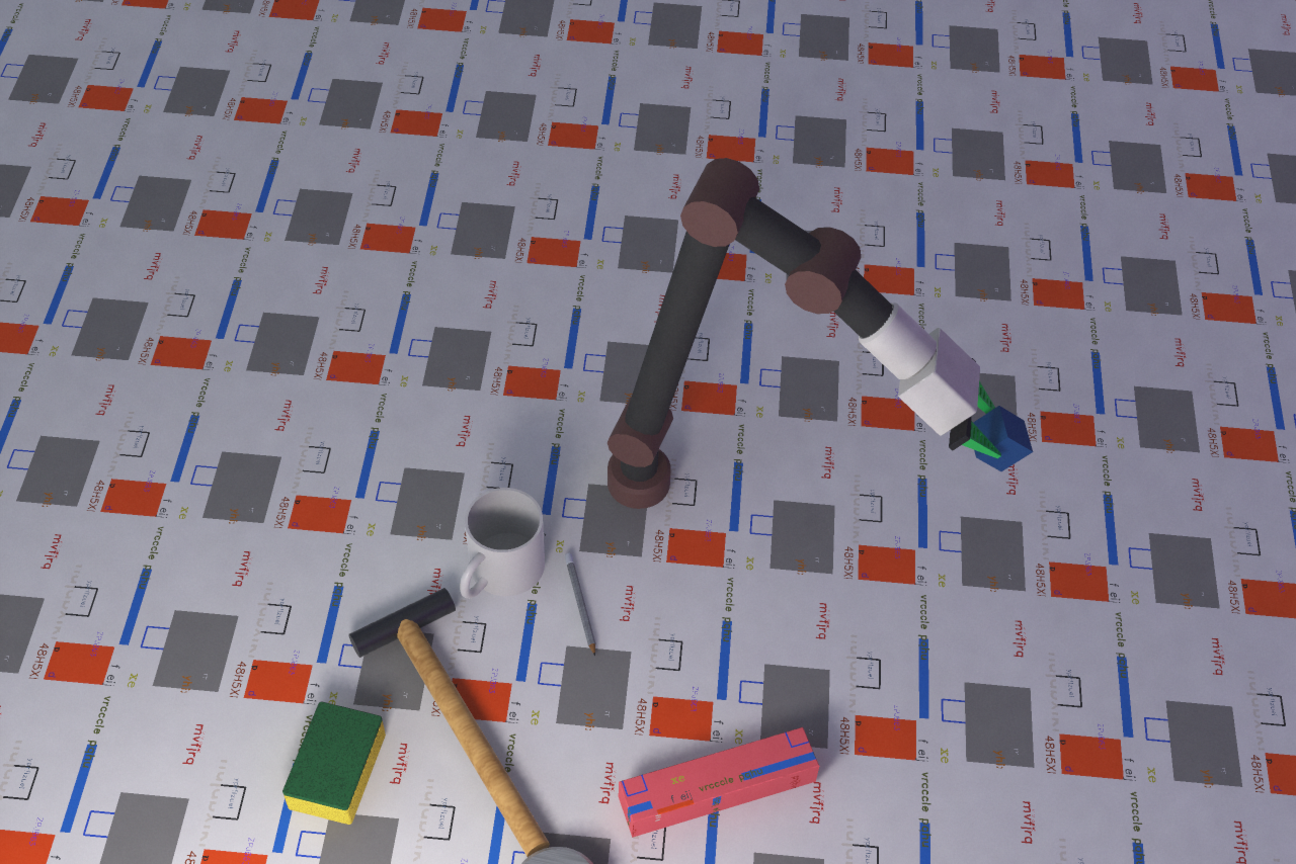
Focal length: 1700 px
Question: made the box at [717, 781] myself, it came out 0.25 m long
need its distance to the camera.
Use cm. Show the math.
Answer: Physical span ≈ 25.0 cm, as given
Opposite edges: (623, 810), (813, 753)
Apparent span = √((813 − 623)² + (810 − 753)²) = 198 px
Distance = focal length × physical span ÷ apparent span = 1700 × 25.0 ÷ 198 = 214.6 cm
